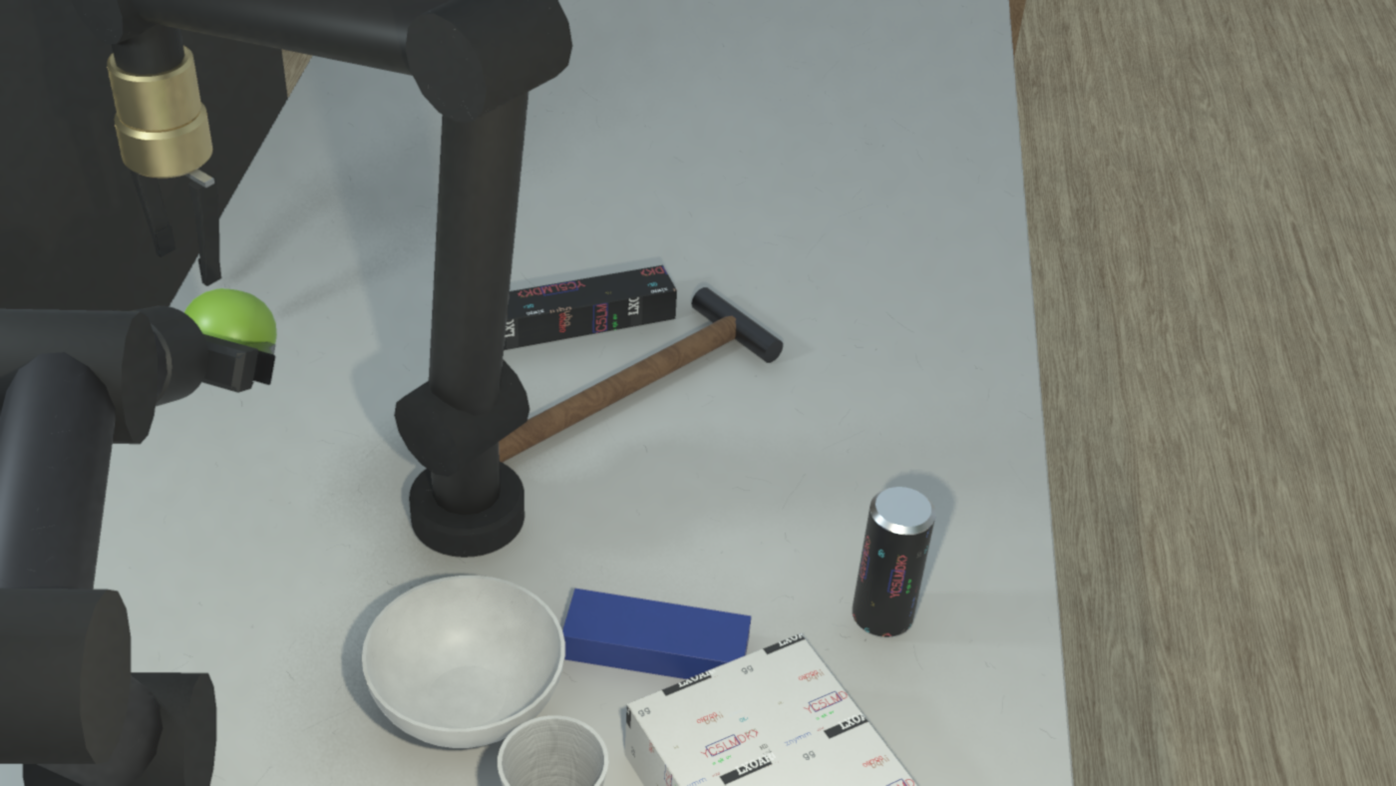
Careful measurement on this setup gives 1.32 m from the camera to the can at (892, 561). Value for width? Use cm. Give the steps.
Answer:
Distance from the camera ≈ 132.0 cm (as stated)
Edges: (860, 556), (923, 567)
Span in the image = sqrt((923 - 860)^2 + (567 - 556)^2) = 64 px
Focal length ≈ 1630 px
Physical span = distance from the camera * span in the image / focal length = 132.0 * 64 / 1630 = 5.2 cm
